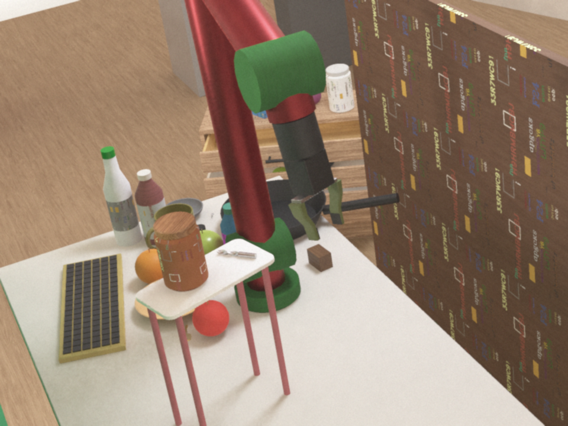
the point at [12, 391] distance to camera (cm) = 329
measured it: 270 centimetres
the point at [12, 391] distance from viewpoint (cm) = 270
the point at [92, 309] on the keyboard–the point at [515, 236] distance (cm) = 71
